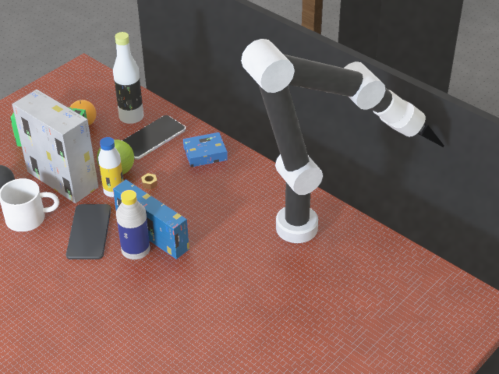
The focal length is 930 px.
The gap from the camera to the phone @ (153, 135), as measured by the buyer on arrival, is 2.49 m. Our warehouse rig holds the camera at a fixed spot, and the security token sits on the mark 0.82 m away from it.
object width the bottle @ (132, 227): 0.07 m
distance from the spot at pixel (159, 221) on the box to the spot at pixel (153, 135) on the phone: 0.42 m
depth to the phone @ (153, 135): 2.49 m
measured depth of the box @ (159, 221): 2.13 m
